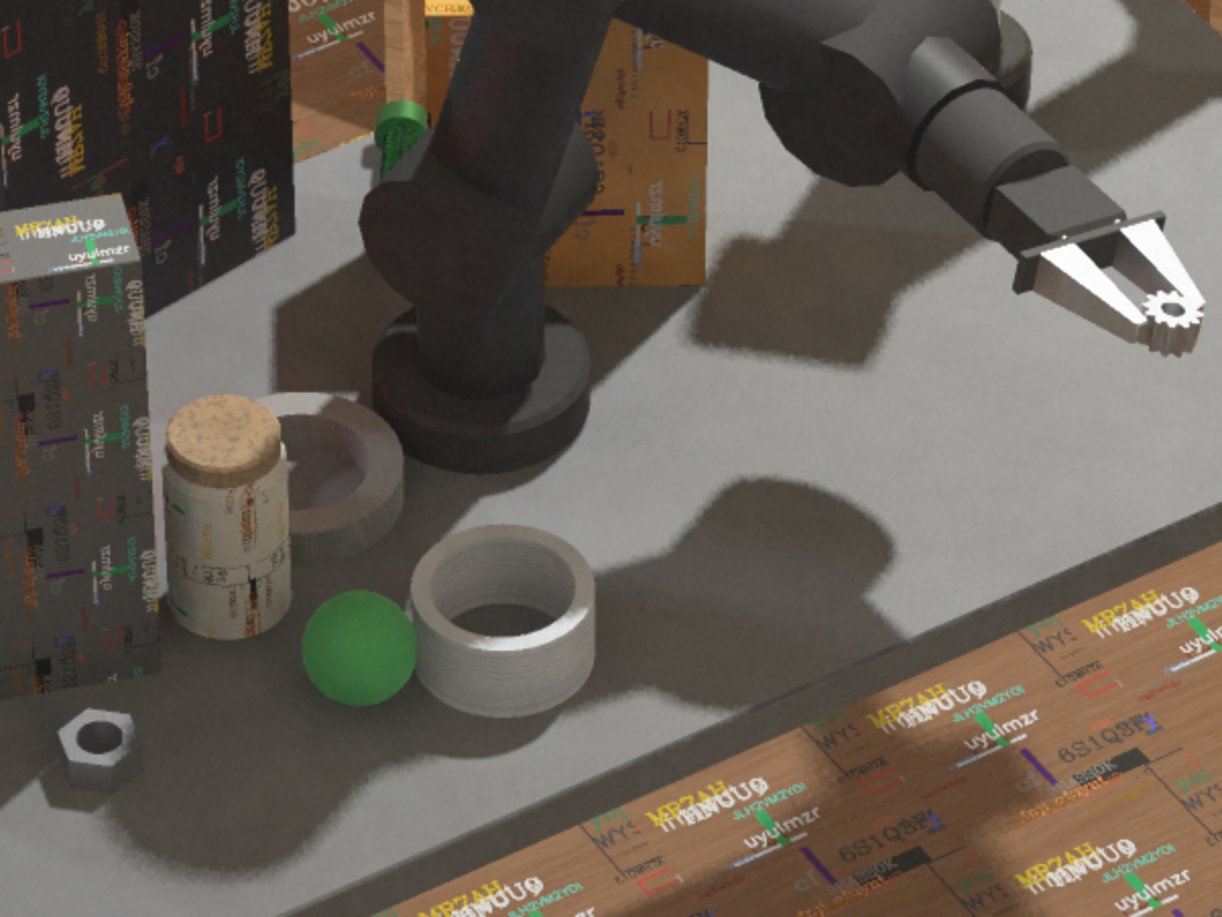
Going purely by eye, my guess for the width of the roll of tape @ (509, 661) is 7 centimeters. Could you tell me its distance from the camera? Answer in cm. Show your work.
Physical size: about 9.4 cm
Edge pixels: (411, 621), (594, 621)
Size in the image = 594 - 411 = 183 px
Focal length: about 7410 px
Depth = focal length * physical size / size in the image = 7410 * 9.4 / 183 = 380.6 cm
